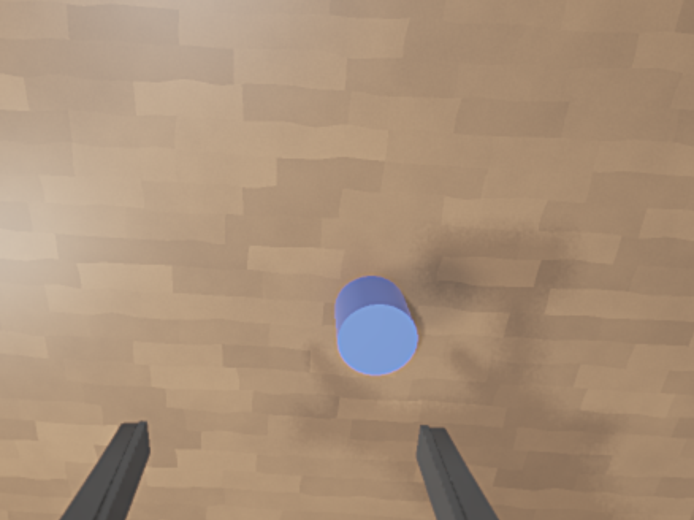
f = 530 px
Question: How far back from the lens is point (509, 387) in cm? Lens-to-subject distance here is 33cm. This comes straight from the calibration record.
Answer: 33 centimeters.

